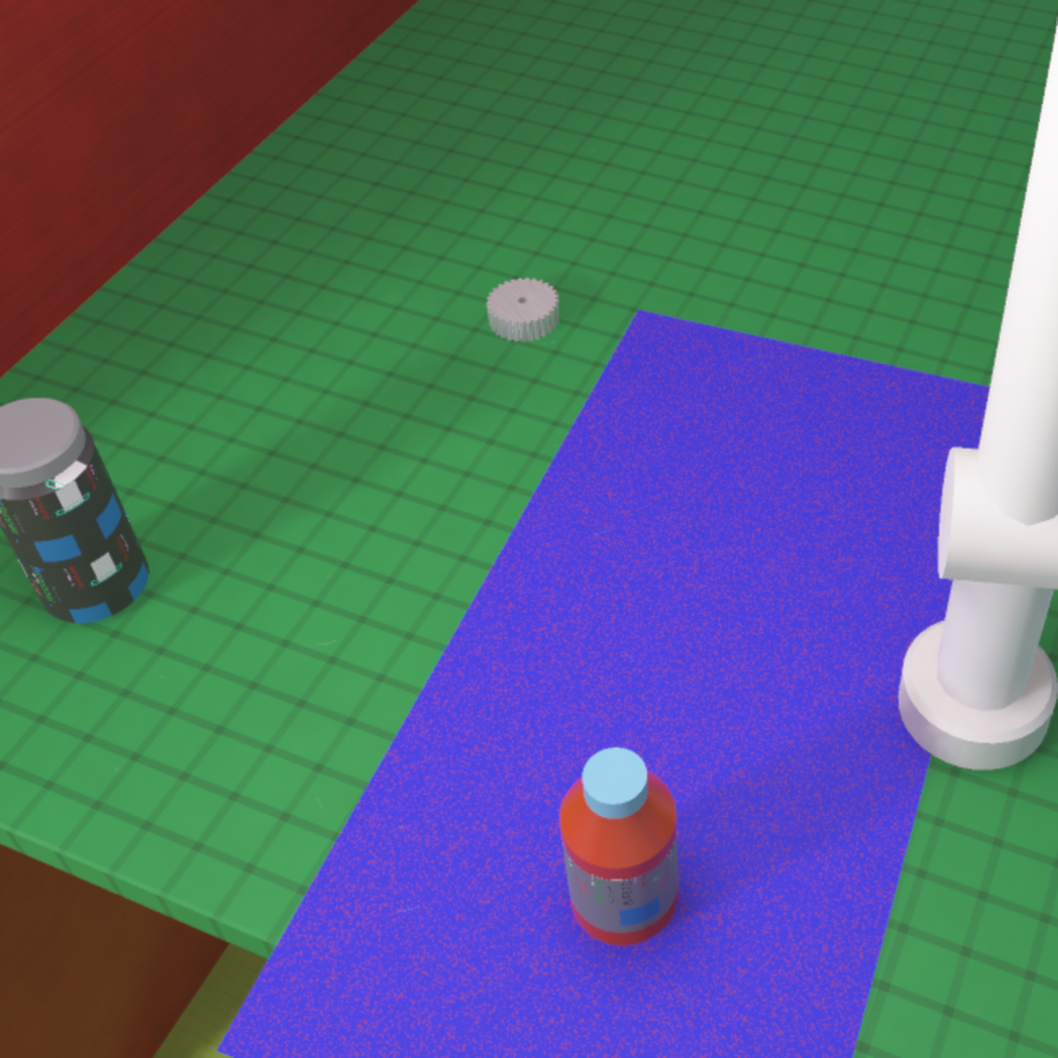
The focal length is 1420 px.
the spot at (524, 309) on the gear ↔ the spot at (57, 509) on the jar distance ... 36.8 cm
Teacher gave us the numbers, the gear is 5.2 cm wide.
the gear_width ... 5.2 cm
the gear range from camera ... 103.6 cm
